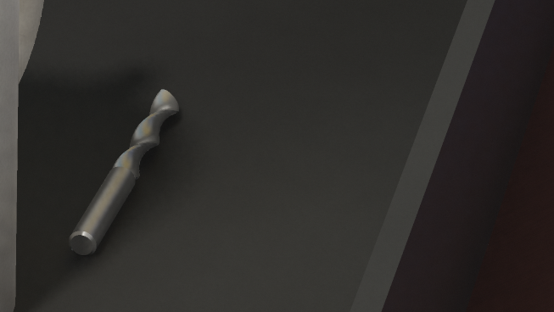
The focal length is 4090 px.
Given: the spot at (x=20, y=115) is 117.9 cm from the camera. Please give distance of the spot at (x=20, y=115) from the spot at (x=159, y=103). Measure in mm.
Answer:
I get 40 millimeters.
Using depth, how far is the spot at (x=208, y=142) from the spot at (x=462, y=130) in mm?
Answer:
I get 148 millimeters.
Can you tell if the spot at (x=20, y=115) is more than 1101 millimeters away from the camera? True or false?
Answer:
true
